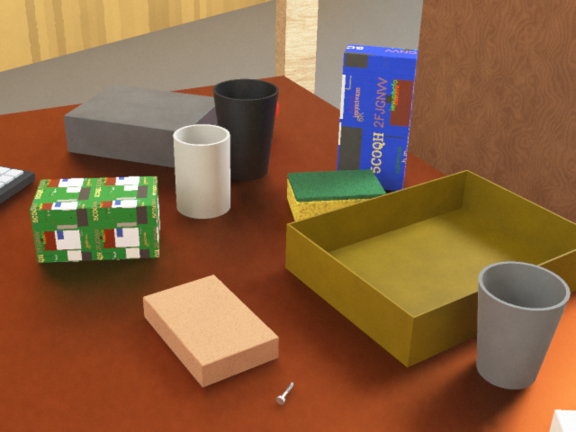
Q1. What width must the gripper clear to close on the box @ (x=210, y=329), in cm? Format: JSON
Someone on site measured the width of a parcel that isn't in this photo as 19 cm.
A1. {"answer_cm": 8}

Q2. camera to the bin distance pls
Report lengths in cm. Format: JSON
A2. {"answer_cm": 83}

